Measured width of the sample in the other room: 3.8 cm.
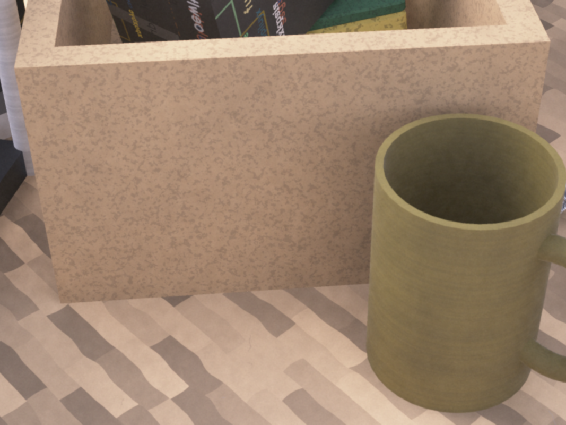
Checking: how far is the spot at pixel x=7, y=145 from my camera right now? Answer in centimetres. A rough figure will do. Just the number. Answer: 55
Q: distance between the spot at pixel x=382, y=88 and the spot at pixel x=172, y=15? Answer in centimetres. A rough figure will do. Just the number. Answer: 11
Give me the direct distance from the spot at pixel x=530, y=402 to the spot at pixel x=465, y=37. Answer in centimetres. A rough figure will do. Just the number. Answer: 15
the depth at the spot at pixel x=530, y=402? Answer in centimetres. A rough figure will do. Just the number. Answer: 44
